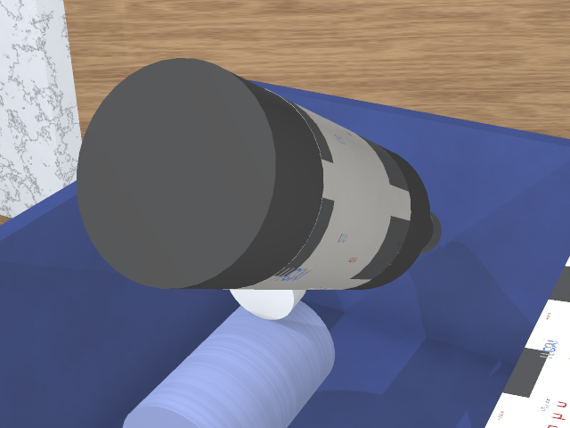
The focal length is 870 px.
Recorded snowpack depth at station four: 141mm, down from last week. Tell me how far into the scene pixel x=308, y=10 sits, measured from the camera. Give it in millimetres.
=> 3075mm
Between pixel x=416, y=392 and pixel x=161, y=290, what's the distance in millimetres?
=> 181mm
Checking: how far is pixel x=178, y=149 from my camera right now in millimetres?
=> 283mm
